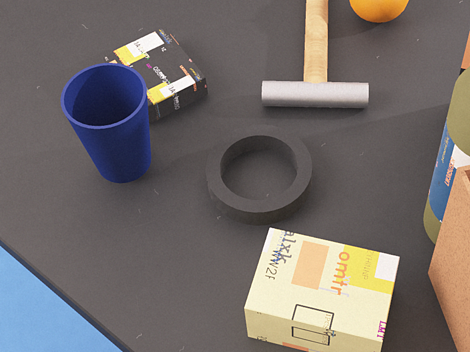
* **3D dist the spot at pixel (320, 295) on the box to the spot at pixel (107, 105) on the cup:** 11.4 inches
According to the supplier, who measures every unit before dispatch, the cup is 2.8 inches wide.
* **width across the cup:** 2.8 inches
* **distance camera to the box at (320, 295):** 25.5 inches
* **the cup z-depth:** 30.6 inches
